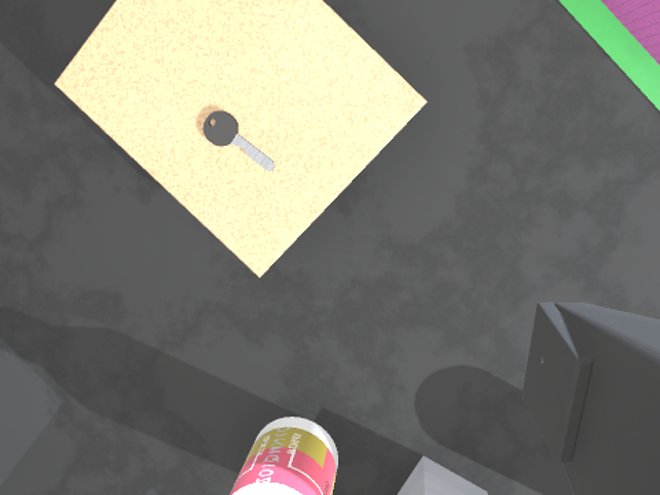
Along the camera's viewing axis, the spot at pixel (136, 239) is 16.7 inches out.
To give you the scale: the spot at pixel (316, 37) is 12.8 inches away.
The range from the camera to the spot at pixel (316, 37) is 12.8 inches.
